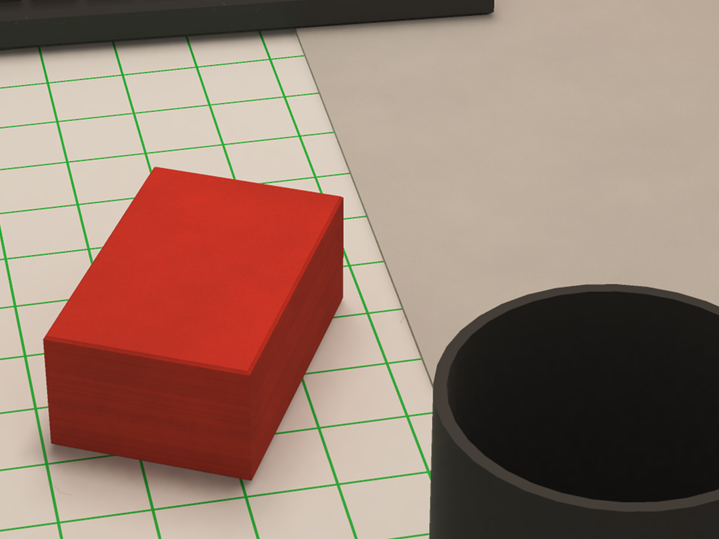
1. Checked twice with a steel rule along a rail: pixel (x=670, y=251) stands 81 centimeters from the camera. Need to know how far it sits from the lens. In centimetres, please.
81 centimeters
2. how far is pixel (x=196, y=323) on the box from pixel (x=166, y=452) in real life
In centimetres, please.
4 centimeters
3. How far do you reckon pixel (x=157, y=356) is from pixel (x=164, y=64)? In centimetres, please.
22 centimeters
